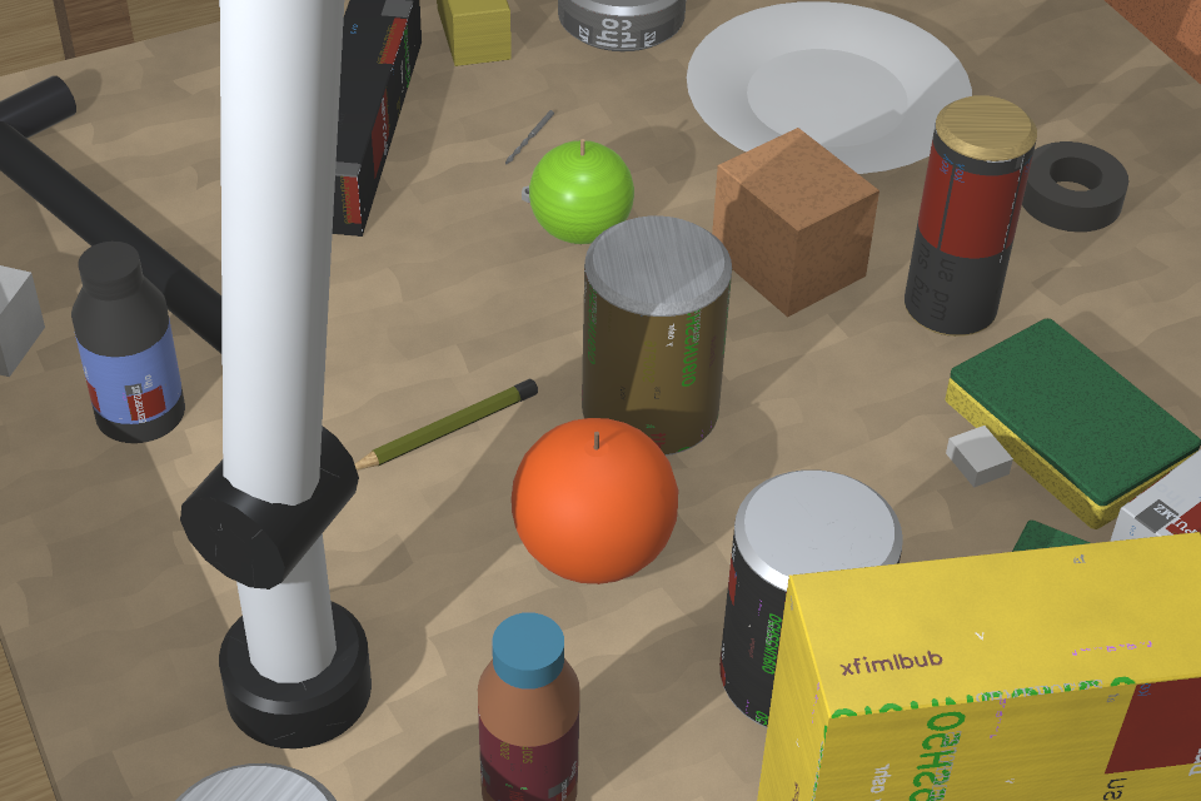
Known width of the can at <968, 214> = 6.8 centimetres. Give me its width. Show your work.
True size = 6.8 cm (from the question)
There's nothing to calculate: the width is 6.8 cm.
